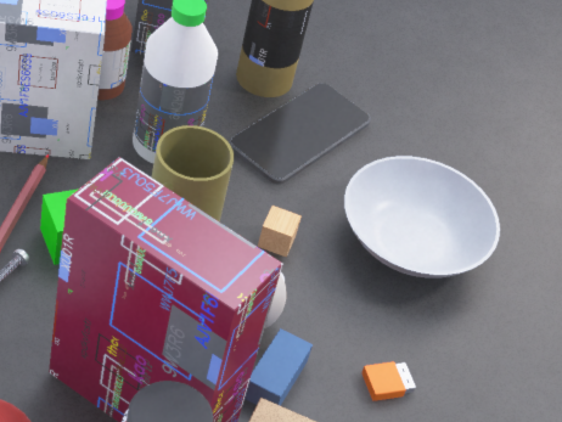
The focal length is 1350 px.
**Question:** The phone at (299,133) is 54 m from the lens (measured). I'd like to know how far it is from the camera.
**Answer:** It looks closer to 53.7 in, so I'd double-check that 54 m.

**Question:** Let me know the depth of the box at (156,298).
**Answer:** 38.3 in

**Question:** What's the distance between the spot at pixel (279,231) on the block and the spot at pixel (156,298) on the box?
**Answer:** 11.1 in

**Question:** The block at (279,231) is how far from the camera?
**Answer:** 48.7 in

